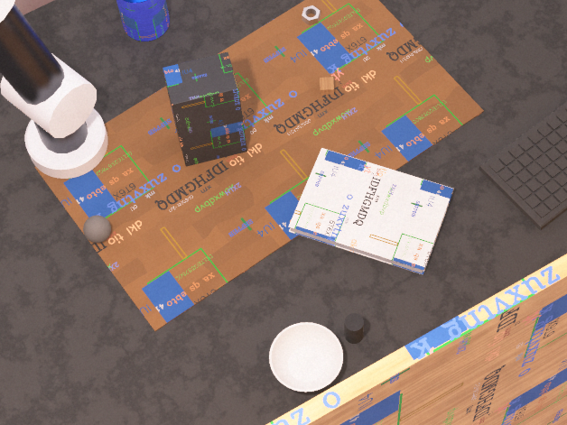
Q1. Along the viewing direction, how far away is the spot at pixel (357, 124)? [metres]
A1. ~1.97 metres

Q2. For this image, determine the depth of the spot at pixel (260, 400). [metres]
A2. ~1.78 metres

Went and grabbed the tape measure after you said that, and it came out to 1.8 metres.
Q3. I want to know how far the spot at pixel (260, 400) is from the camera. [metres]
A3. 1.8 metres

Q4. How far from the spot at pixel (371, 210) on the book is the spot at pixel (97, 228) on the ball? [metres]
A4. ~0.4 metres

